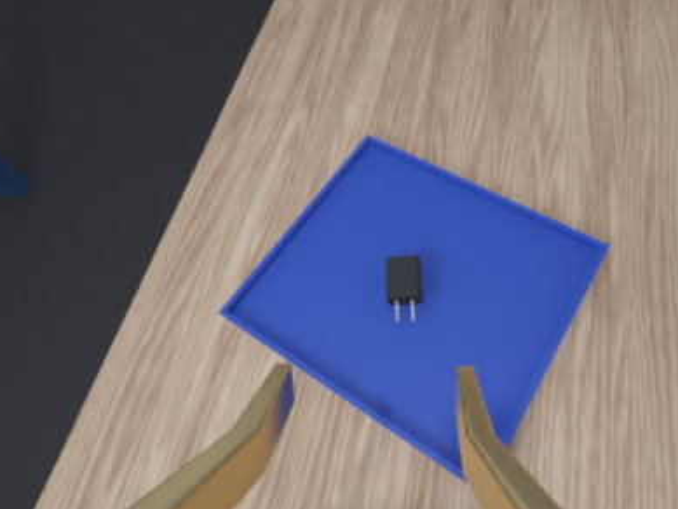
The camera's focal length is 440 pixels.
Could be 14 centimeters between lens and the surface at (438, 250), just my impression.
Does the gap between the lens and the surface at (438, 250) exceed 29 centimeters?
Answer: yes
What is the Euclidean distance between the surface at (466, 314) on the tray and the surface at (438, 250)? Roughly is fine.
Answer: approximately 6 centimeters
